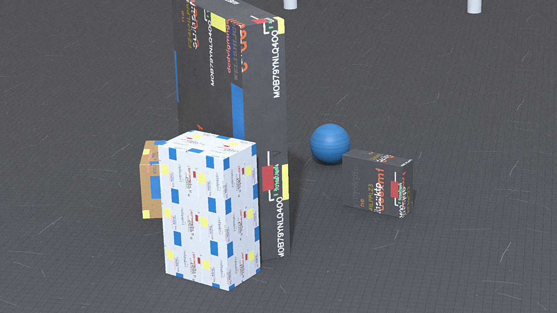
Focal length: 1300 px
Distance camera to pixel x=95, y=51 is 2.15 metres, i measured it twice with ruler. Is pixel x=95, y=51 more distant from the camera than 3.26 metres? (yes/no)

no

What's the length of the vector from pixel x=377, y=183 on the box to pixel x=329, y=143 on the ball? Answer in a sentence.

The straight-line distance between pixel x=377, y=183 on the box and pixel x=329, y=143 on the ball is 0.15 metres.

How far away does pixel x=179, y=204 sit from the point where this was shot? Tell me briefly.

The camera sees pixel x=179, y=204 at a depth of 1.28 metres.

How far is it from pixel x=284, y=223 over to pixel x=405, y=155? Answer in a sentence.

In the real scene, pixel x=284, y=223 and pixel x=405, y=155 are separated by 0.34 metres, point to point.

